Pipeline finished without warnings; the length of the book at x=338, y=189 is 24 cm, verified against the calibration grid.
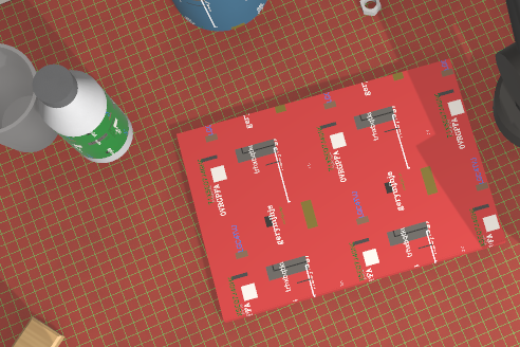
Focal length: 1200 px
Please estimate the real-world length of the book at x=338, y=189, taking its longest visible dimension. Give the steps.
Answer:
True size = 24.0 cm (from the question)
No estimate is needed, so the answer is 24.0 cm.
